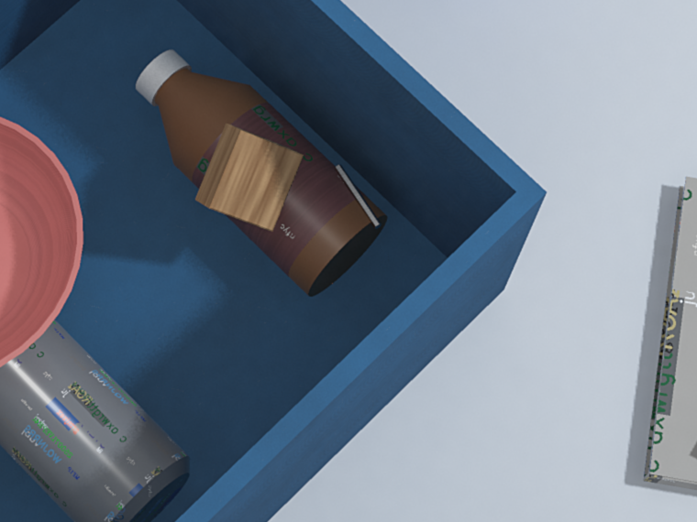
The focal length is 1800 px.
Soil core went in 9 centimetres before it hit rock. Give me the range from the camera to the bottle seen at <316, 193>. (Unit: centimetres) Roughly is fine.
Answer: Approx. 94 centimetres
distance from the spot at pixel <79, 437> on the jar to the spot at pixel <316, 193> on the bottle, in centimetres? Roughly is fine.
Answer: Approx. 18 centimetres
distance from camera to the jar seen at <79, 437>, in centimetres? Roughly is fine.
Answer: Approx. 90 centimetres
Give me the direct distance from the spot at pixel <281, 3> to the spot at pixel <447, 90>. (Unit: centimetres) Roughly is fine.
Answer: Approx. 16 centimetres
